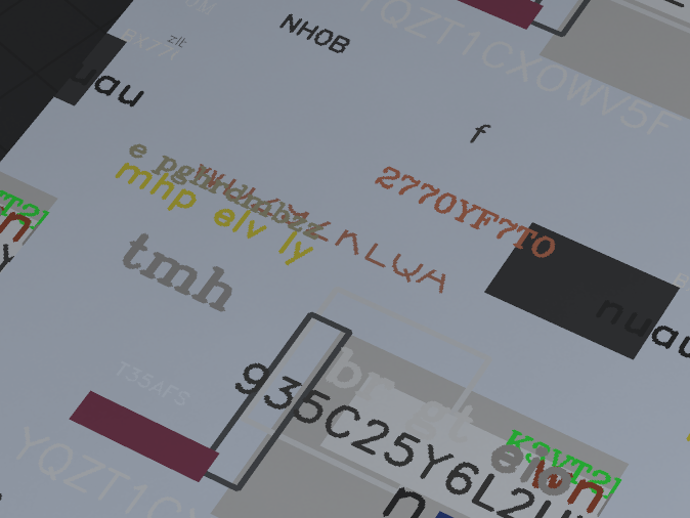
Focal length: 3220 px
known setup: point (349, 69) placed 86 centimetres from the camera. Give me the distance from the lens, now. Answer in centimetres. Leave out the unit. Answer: 86
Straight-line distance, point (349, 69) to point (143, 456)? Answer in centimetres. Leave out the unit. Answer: 13.3
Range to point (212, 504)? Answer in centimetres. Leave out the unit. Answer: 77.9
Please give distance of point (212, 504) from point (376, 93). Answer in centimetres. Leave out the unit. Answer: 13.4
